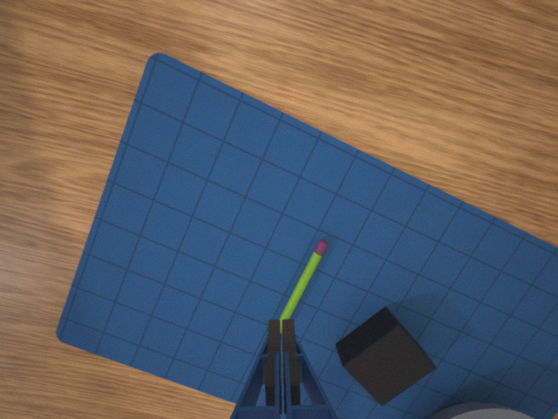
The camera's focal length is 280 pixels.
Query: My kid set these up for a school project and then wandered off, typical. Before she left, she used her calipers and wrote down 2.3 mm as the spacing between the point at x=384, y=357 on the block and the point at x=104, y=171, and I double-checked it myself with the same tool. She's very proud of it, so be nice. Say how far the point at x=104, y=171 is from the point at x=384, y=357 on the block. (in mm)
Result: About 302 mm, going by the photo. Is 2.3 mm a typo?
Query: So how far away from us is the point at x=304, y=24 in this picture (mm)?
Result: Approx. 227 mm
